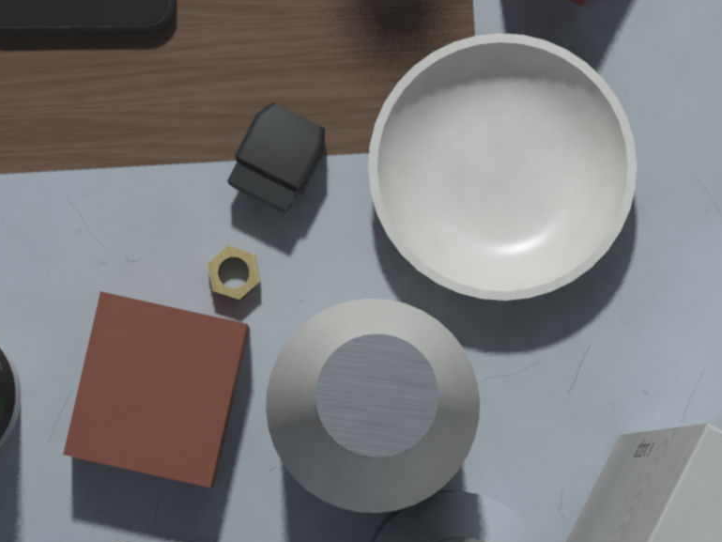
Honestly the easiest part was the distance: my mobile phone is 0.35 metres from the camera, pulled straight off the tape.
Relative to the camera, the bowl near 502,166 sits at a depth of 0.84 metres.
